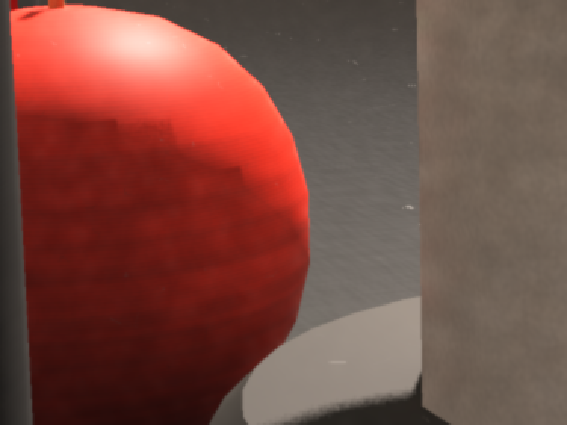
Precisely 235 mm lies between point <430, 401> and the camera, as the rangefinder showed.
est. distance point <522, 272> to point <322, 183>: 452 mm
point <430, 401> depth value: 235 mm
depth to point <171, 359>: 310 mm
